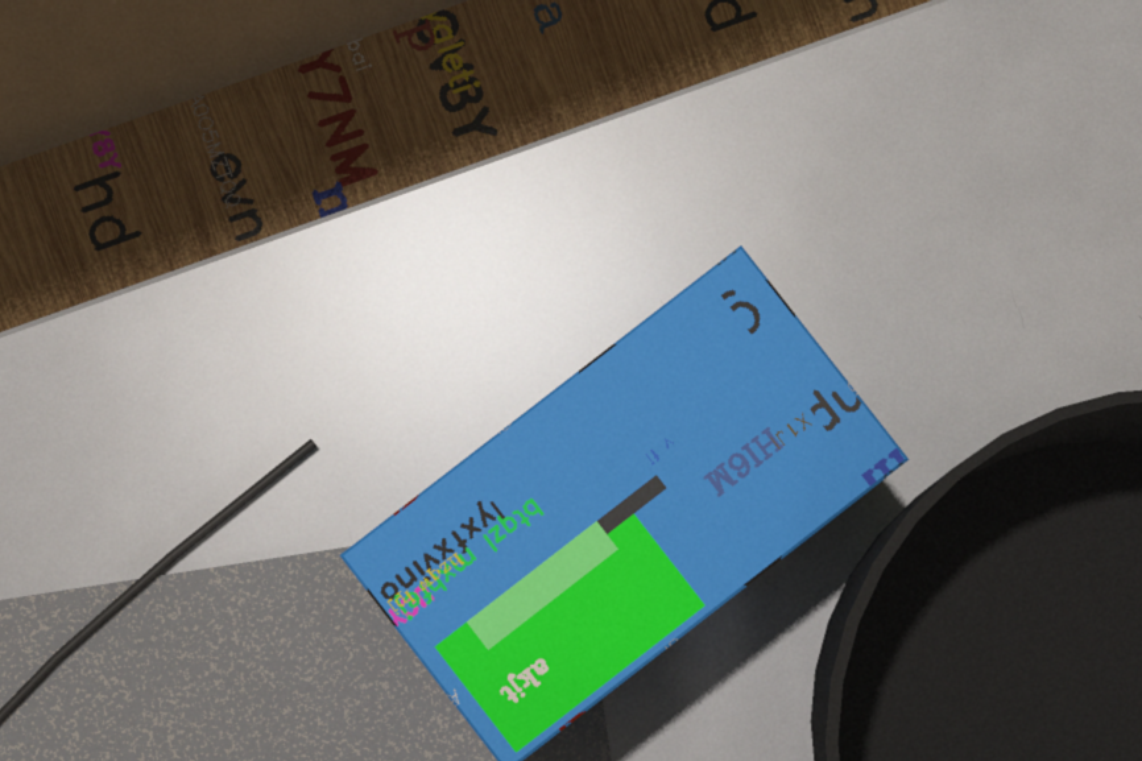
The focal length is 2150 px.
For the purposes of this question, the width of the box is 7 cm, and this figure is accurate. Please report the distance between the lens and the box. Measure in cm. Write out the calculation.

Physical size ~ 7.0 cm (your figure)
Edges: (541, 401), (708, 616)
Apparent size = sqrt((708 - 541)**2 + (616 - 401)**2) = 272 px
Distance = focal length * physical size / apparent size = 2150 * 7.0 / 272 = 55.3 cm
